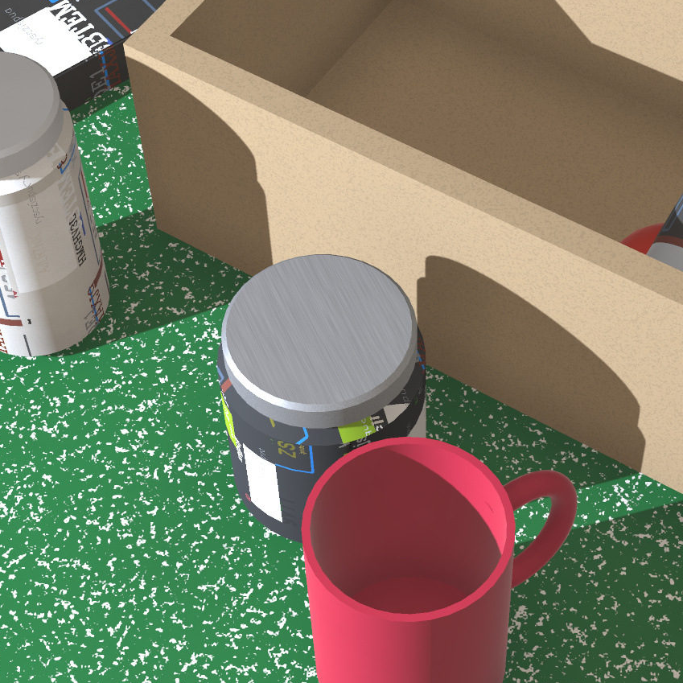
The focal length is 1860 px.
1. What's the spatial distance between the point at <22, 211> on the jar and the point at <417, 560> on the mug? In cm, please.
21.1cm
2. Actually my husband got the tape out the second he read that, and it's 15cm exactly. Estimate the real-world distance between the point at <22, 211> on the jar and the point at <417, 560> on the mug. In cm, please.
15cm
